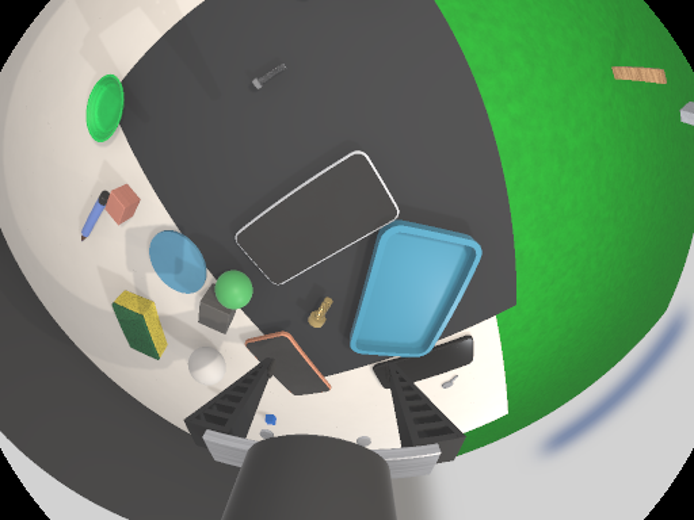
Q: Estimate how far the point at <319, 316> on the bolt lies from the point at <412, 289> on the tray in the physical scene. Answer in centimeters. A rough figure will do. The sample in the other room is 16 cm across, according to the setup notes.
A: 11 cm
